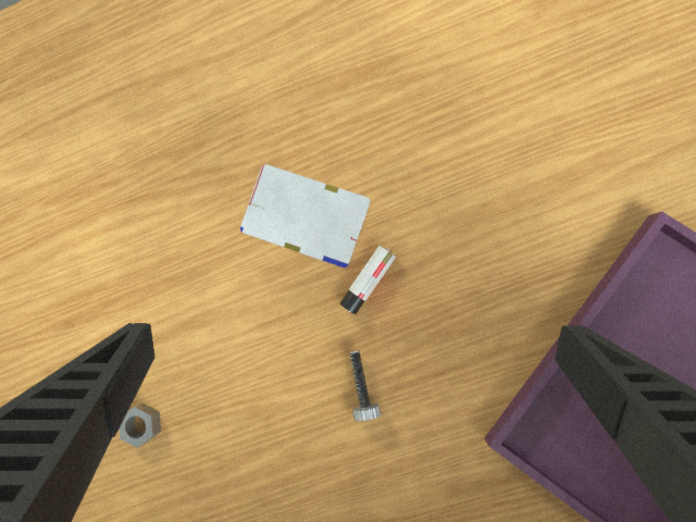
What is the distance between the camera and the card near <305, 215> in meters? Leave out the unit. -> 0.382
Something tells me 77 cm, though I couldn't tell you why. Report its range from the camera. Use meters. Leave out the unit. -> 0.382
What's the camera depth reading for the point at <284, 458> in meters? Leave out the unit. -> 0.375
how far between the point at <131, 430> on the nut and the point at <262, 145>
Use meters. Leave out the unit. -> 0.234
